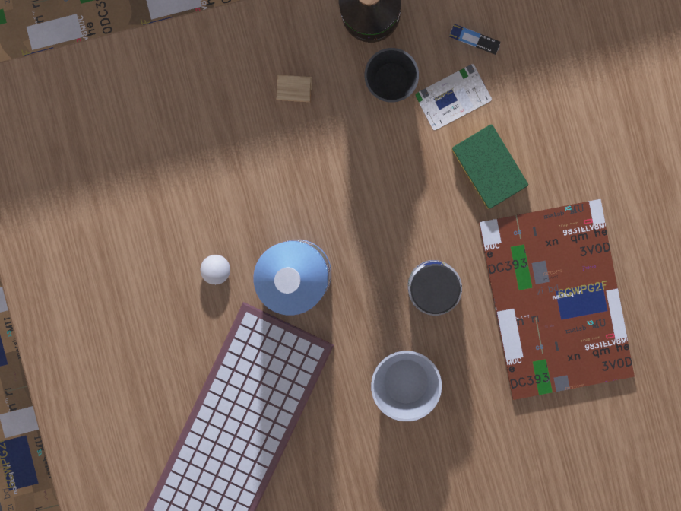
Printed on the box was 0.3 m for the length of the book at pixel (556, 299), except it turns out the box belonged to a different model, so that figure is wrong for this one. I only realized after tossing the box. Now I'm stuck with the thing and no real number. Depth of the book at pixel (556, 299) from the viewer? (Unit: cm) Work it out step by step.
Real span ≈ 23.4 cm
Edge pixels: (539, 210), (573, 388)
Span in the image = √((573 - 539)² + (388 - 210)²) = 181 px
Focal length ≈ 2330 px
Depth = focal length · real span / span in the image = 2330 · 23.4 / 181 = 301.2 cm
